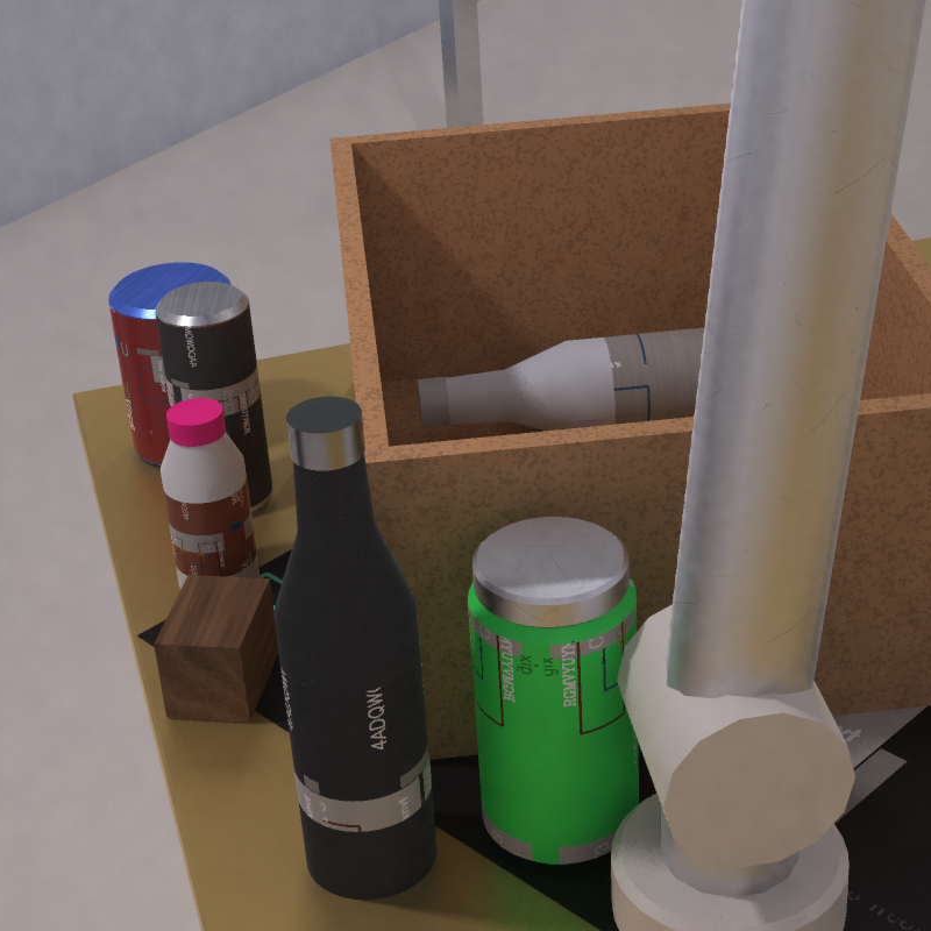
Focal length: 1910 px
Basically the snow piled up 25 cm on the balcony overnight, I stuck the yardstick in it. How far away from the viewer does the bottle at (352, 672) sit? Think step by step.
Physical span ≈ 5.8 cm
Edge pixels: (280, 656), (418, 639)
Apparent span = √((418 - 280)² + (656 - 639)²) = 139 px
Depth = focal length × physical span / apparent span = 1910 × 5.8 / 139 = 79.7 cm
